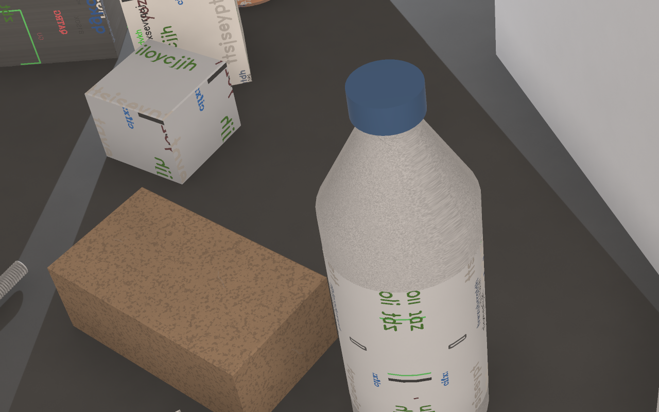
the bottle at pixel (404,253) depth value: 41.5 centimeters.
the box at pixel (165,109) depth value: 64.2 centimeters.
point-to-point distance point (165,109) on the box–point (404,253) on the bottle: 27.2 centimeters.
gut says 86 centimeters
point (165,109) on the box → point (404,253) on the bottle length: 27.2 centimeters.
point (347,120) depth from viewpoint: 69.8 centimeters.
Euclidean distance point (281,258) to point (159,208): 8.3 centimeters.
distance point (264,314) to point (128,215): 11.2 centimeters.
